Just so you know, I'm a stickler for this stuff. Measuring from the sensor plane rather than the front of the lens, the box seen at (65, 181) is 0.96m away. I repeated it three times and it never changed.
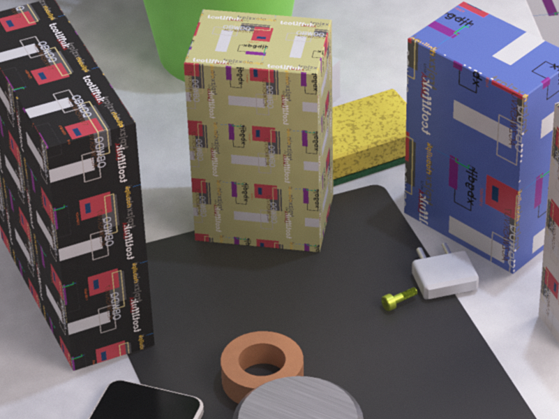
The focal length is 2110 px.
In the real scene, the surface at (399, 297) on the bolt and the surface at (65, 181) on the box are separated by 0.2m, point to point.
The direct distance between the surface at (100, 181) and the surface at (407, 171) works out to 0.2m.
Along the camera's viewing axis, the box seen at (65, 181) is 0.96m out.
